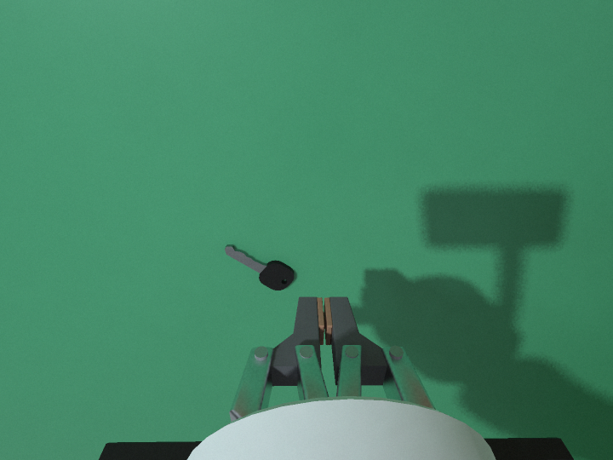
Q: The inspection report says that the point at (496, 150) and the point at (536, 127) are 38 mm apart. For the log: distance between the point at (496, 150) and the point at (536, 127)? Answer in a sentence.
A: The answer is 38 mm.
